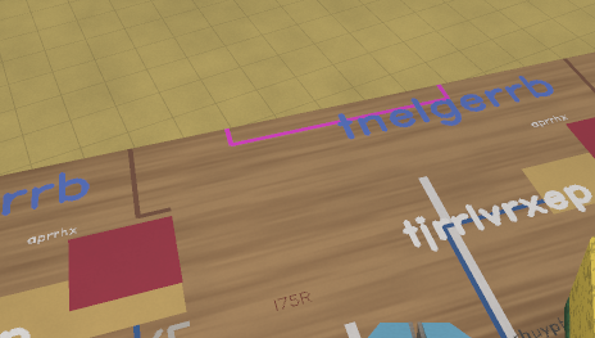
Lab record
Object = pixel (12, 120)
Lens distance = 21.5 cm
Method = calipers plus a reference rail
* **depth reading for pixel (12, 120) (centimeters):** 21.5
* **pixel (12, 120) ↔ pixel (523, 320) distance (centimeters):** 16.2
